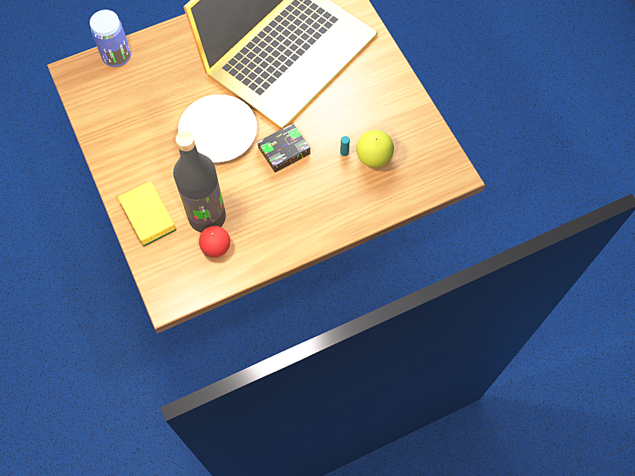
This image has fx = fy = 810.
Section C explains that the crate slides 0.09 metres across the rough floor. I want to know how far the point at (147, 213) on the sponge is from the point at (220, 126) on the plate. around 0.25 metres
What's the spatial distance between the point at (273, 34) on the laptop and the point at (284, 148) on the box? around 0.3 metres
